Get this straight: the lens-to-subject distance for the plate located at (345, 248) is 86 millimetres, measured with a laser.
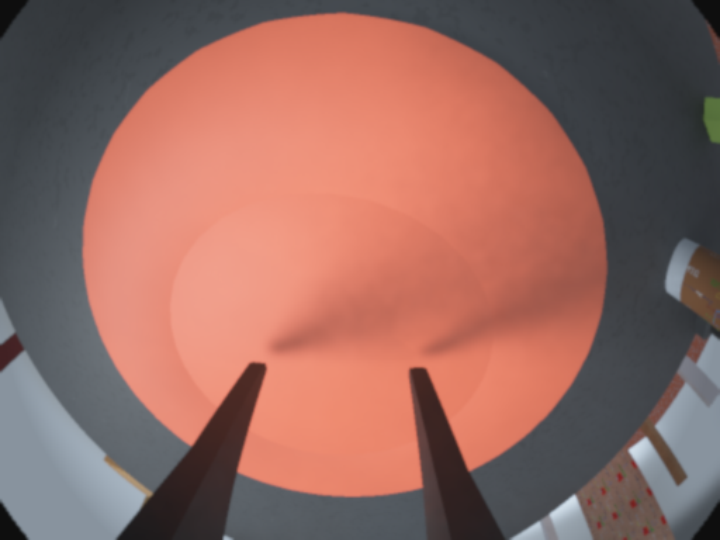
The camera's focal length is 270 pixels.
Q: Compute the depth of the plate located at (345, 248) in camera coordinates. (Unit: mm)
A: 86 millimetres
